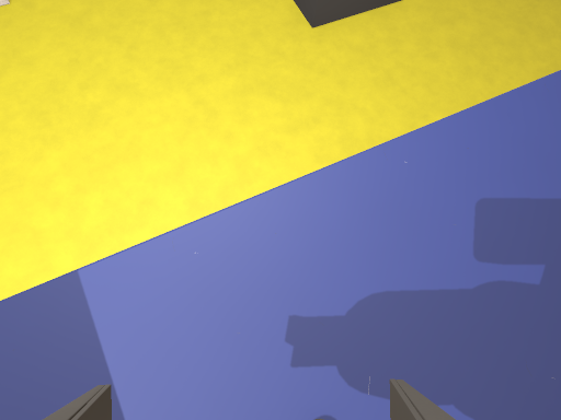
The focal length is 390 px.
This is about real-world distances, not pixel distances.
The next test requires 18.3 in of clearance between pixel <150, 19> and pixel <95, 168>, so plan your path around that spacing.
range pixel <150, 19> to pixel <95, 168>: 23.6 in
